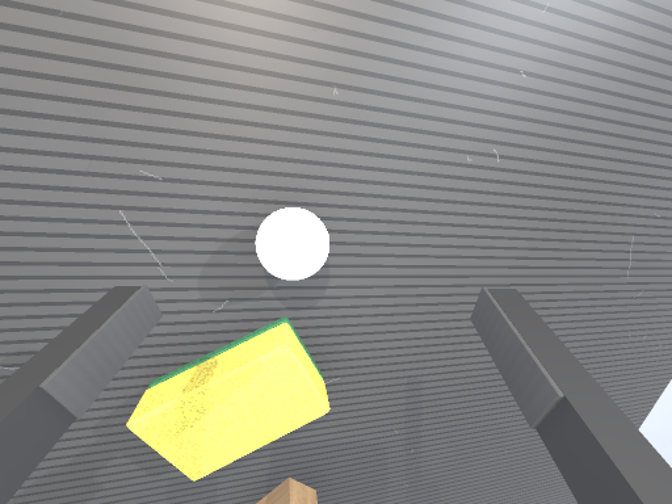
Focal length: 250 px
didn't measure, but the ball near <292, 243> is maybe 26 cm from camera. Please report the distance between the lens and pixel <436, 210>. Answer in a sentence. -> I'd estimate 17.3 cm.
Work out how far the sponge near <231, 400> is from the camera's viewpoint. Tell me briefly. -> Looks like 15.1 cm.
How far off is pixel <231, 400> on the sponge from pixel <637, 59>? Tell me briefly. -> Around 34.1 cm.
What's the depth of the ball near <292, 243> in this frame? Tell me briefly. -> Roughly 11.9 cm.
